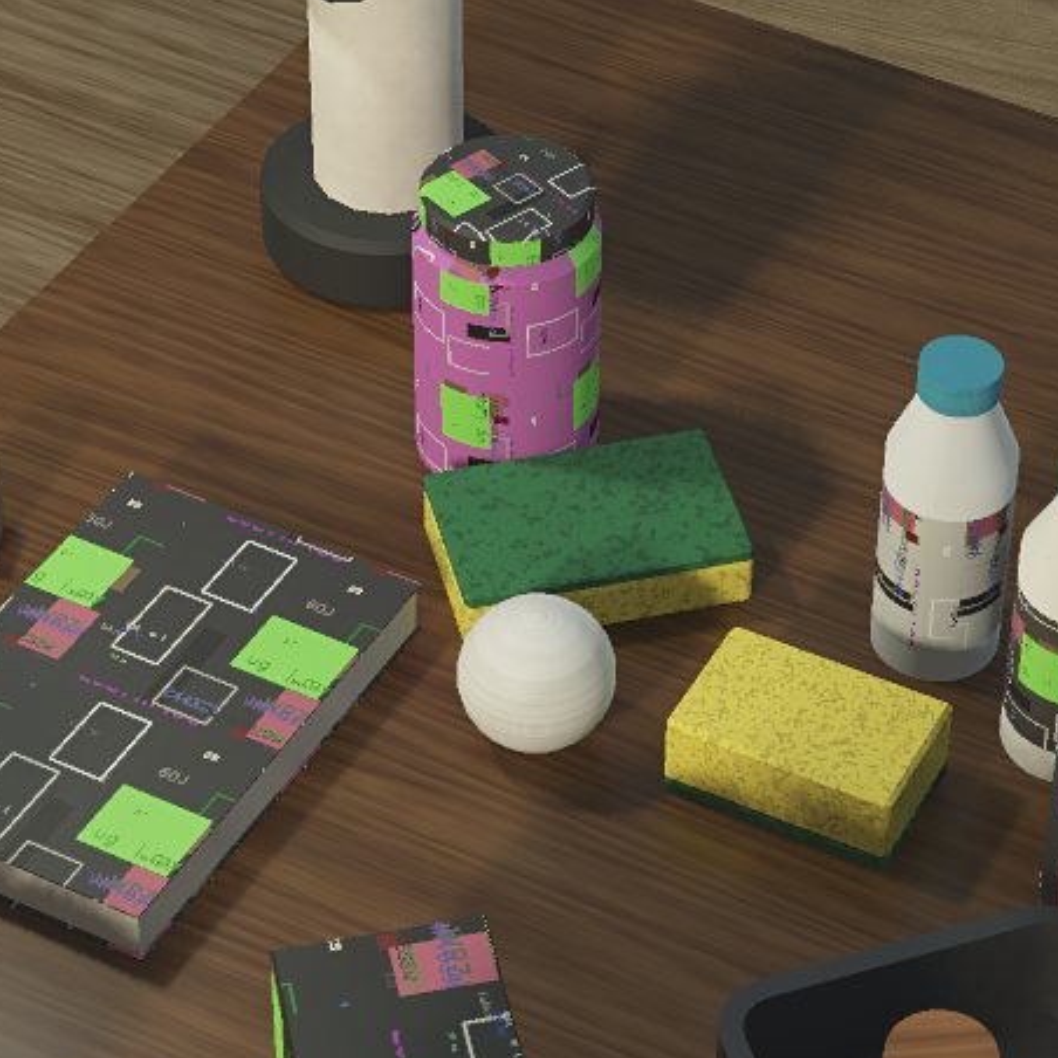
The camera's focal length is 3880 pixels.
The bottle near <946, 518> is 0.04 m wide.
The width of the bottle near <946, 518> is 0.04 m.
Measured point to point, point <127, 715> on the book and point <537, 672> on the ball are 0.12 m apart.
